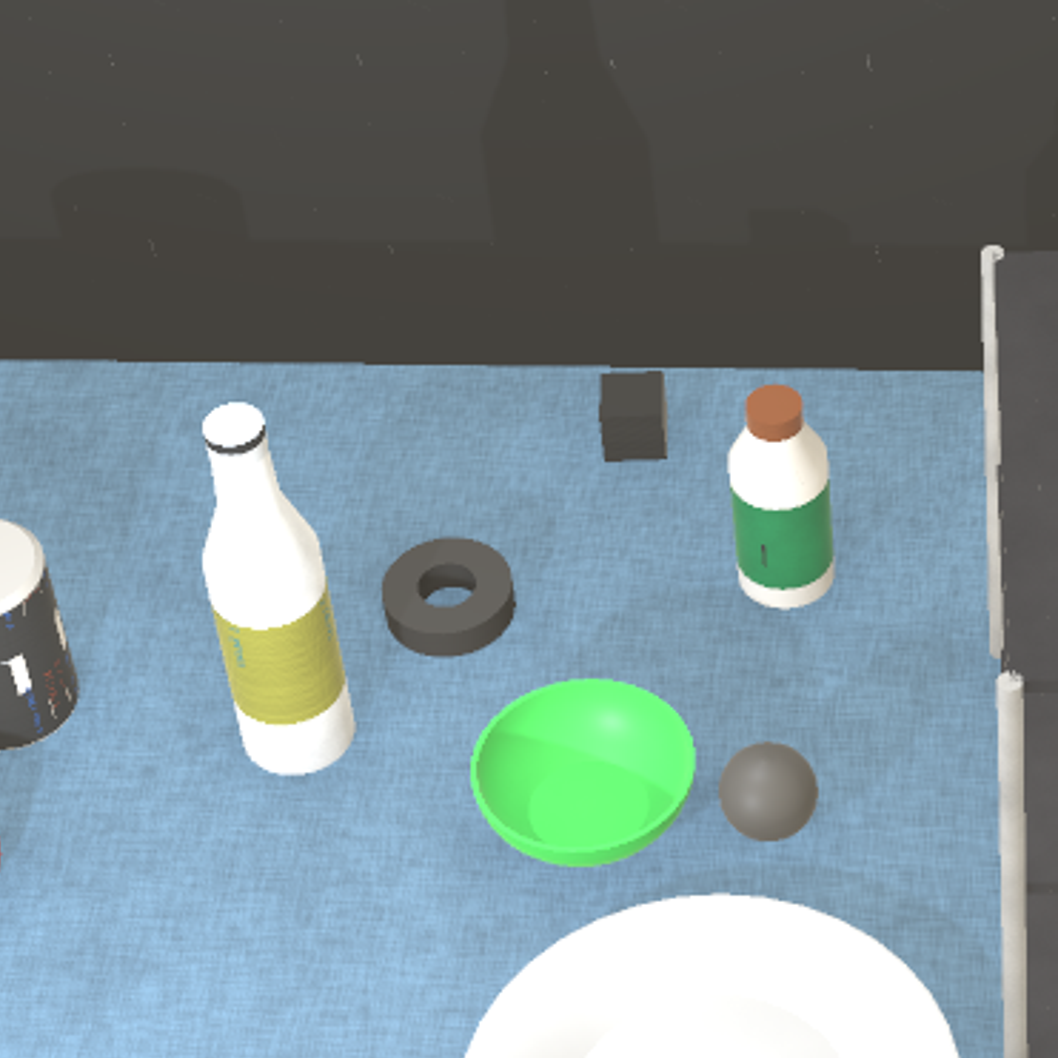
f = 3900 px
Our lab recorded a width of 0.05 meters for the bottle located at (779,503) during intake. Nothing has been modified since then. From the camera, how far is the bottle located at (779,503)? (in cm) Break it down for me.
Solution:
Actual size ≈ 5.0 cm (from the question)
Opposite edges: (734, 500), (828, 492)
Apparent size = √((828 − 734)² + (500 − 492)²) = 94 px
Distance = focal length × actual size / apparent size = 3900 × 5.0 / 94 = 207.4 cm
